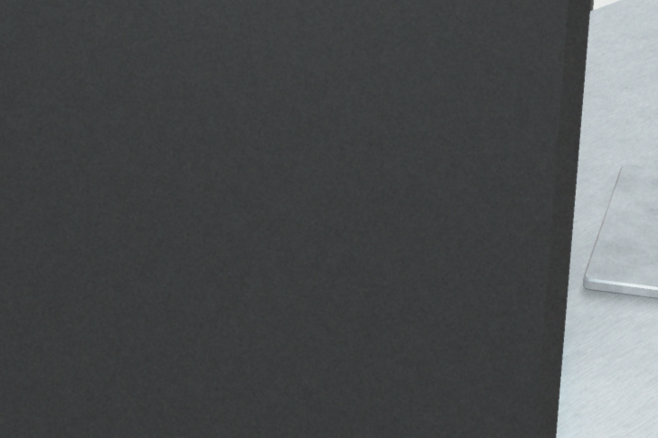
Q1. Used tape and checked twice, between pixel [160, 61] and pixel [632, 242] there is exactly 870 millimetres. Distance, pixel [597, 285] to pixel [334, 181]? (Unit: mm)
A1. ~800 millimetres.

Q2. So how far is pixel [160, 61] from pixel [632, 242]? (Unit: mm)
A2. 870 millimetres.

